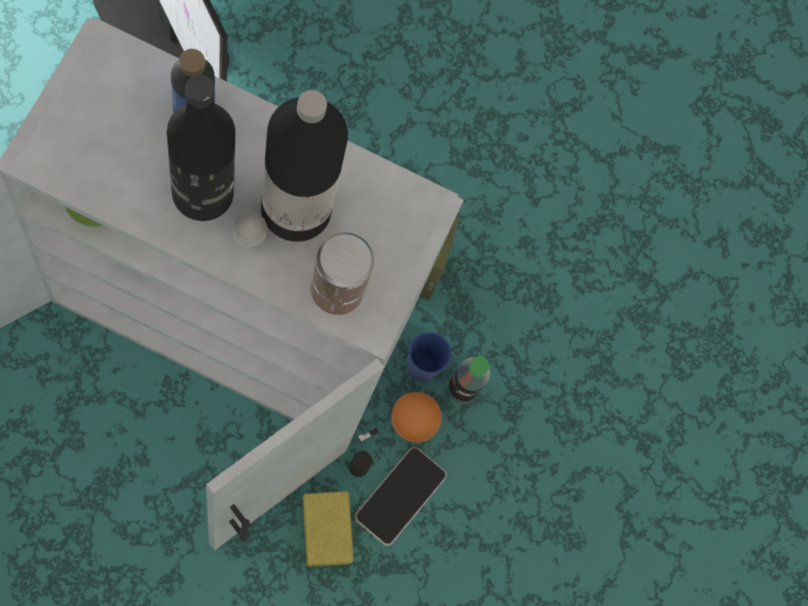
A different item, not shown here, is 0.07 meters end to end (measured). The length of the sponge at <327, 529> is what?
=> 0.11 meters.
